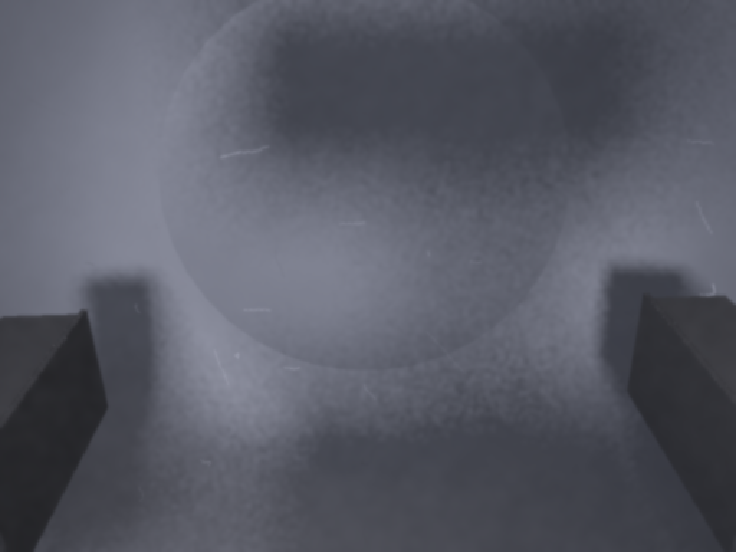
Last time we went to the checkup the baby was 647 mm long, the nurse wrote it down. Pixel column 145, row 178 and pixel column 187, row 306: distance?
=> 26 mm
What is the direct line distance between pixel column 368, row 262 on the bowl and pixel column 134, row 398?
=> 52 mm
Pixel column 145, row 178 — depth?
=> 125 mm
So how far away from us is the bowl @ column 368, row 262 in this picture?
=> 131 mm
